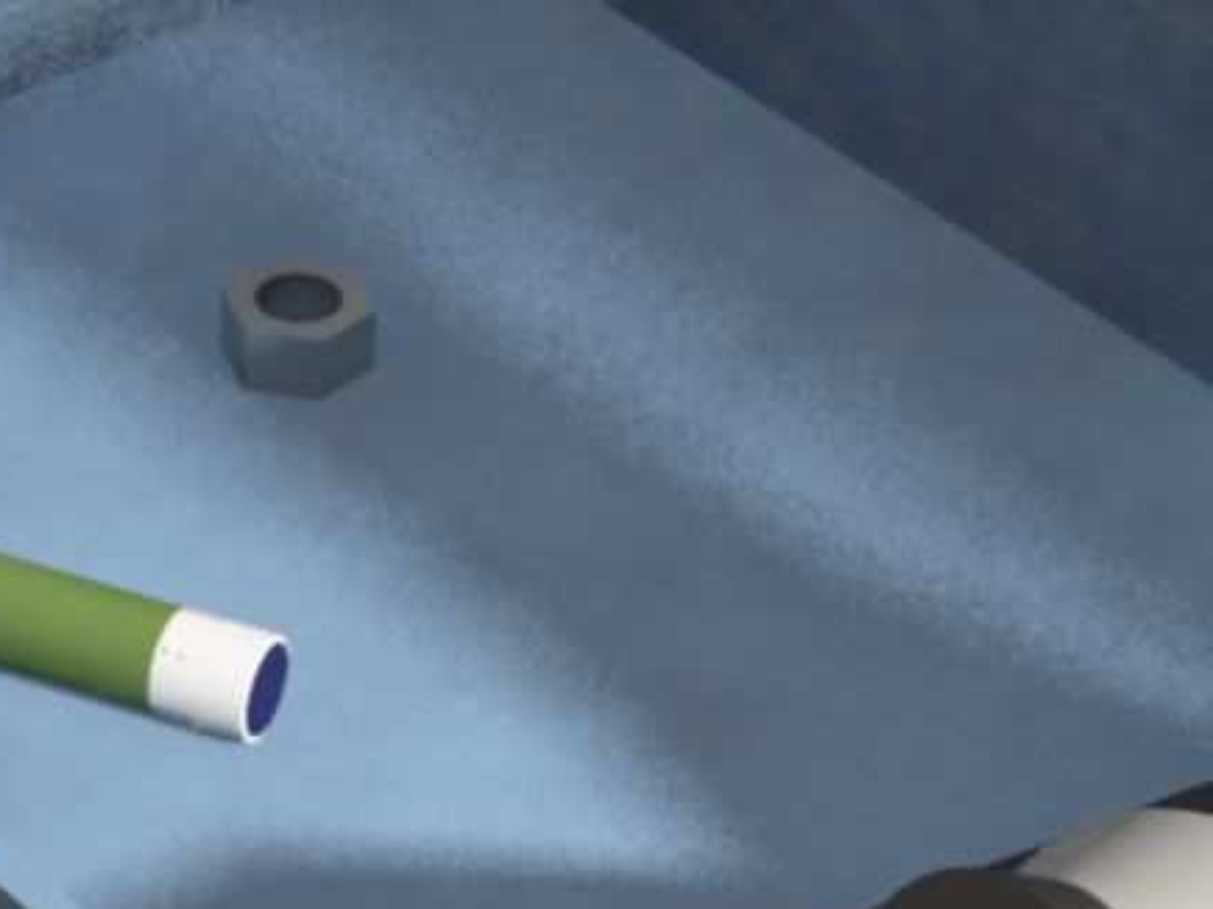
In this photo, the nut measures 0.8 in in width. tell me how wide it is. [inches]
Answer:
0.8 in
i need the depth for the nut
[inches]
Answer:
32.2 in
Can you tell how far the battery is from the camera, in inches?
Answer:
29.9 in
